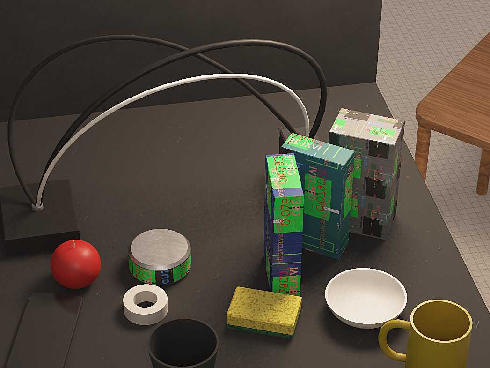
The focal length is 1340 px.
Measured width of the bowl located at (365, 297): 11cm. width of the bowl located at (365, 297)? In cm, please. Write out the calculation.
Real size = 11.0 cm (your figure)
No estimate is needed, so the answer is 11.0 cm.
